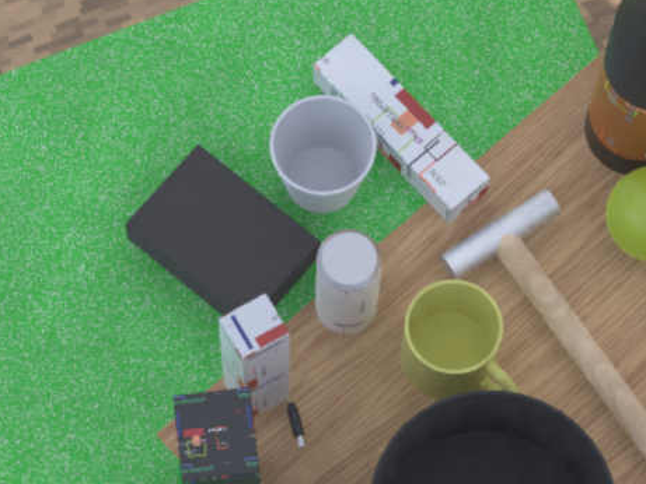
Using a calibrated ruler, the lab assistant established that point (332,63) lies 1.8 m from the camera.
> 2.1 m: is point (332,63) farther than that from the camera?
no
